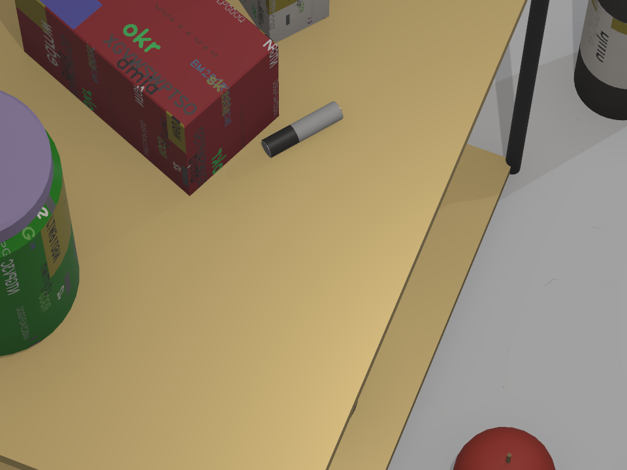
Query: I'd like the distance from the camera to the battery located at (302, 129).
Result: ~1.29 m
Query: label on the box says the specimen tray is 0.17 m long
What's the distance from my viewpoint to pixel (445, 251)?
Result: ~1.55 m
